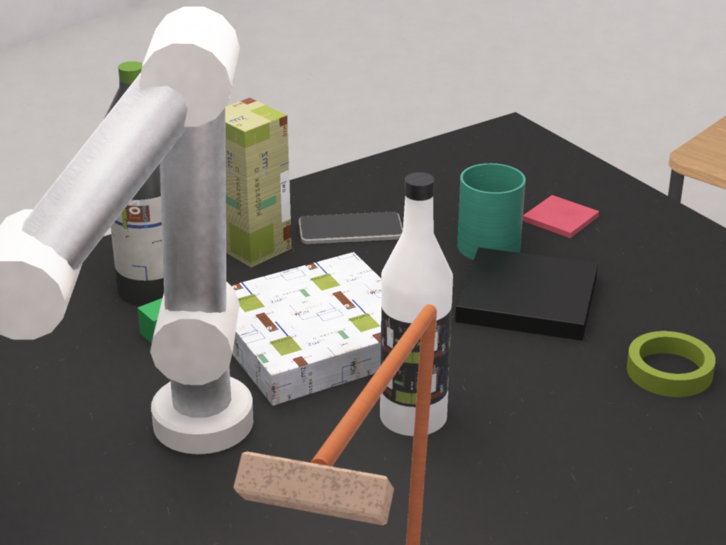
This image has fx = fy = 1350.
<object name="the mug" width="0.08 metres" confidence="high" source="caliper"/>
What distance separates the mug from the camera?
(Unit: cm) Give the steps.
Real size = 8.0 cm (given)
Edges: (458, 210), (522, 213)
Apparent size = sqrt((522 - 458)^2 + (213 - 210)^2) = 64 px
Distance = focal length * real size / apparent size = 1350 * 8.0 / 64 = 168.8 cm
